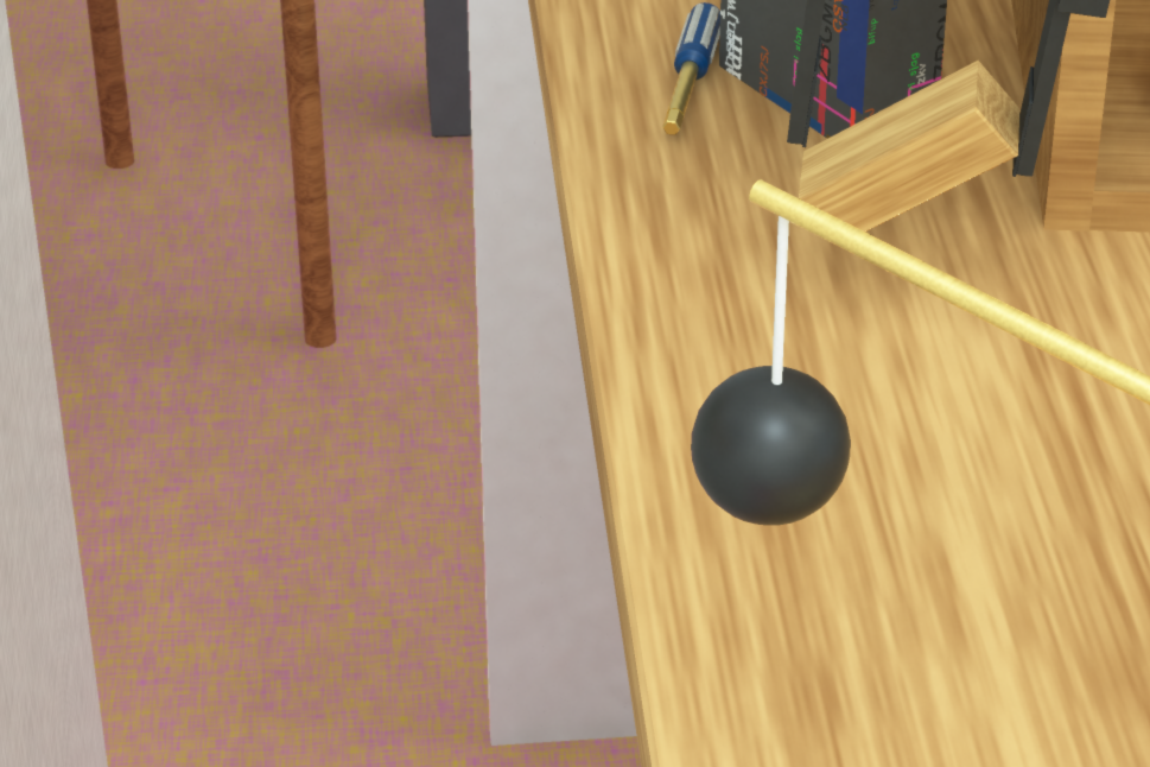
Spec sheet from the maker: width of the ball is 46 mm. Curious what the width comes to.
46 mm
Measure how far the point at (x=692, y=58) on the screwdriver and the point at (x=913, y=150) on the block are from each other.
275 mm
